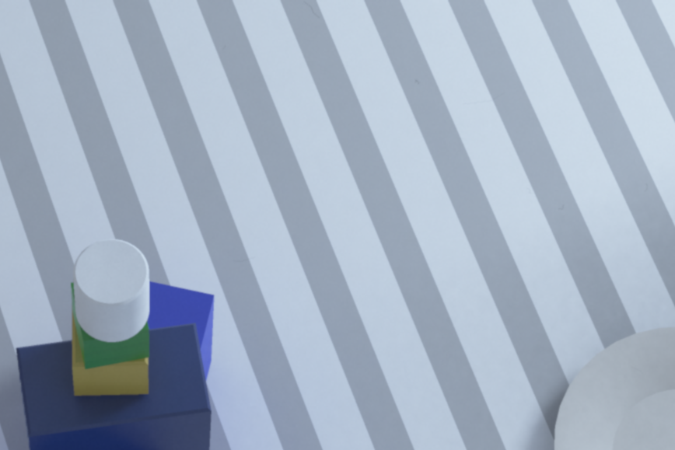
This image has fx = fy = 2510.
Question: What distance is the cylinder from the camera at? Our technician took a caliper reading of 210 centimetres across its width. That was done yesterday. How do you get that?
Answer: 210 centimetres can't be right, so I'll go by the picture.
Physical span ≈ 3.2 cm
Edges: (74, 290), (148, 290)
Span in pixels = 148 − 74 = 74 px
Distance = focal length × physical span ÷ span in pixels = 2510 × 3.2 ÷ 74 = 108.5 cm
